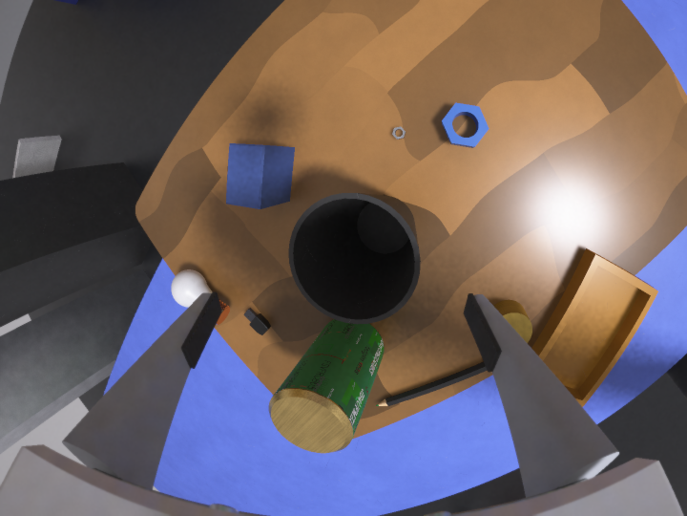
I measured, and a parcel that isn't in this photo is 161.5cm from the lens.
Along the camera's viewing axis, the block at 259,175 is 23.4cm out.
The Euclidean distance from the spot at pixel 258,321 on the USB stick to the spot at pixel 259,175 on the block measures 16.8cm.
